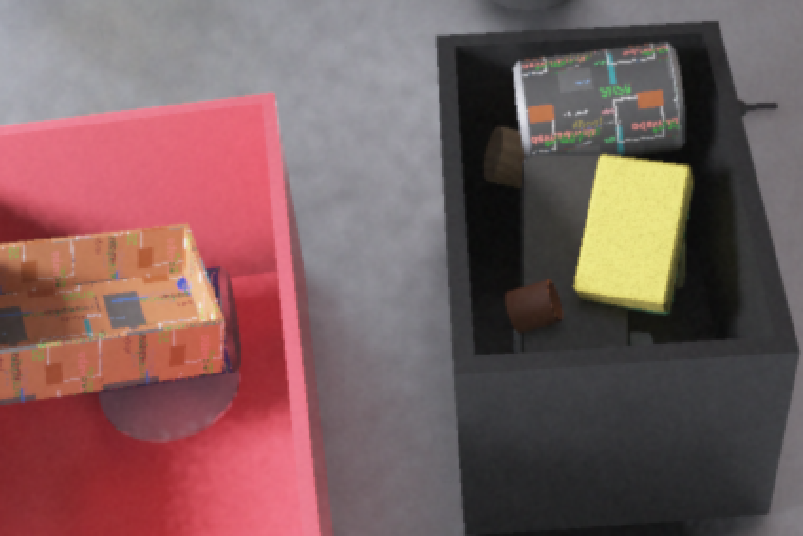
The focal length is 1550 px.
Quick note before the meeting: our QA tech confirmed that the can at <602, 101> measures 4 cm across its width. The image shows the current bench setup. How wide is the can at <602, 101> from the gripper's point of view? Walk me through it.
Actual size = 4.0 cm (your figure)
There's nothing to calculate: the width is 4.0 cm.
